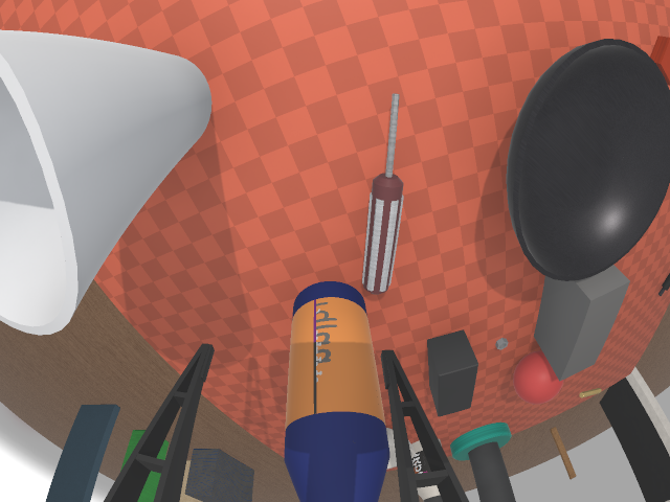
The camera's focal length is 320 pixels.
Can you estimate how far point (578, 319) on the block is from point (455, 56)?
Roughly 0.177 m.
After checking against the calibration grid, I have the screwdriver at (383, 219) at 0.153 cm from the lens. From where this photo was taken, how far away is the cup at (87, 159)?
Roughly 0.042 m.
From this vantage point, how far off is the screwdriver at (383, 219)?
That 0.153 cm doesn't fit this picture. I'd estimate 0.153 m.
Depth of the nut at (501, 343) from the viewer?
Roughly 0.233 m.
